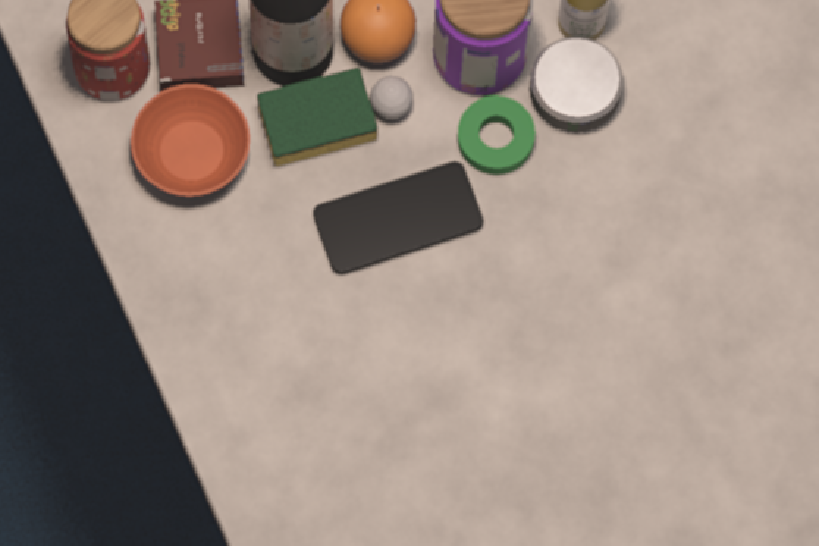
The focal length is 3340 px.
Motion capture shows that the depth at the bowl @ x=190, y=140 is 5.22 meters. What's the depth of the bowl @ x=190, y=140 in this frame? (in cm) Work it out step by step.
Depth ≈ 522.0 cm (as stated)
Answer: 522.0 cm
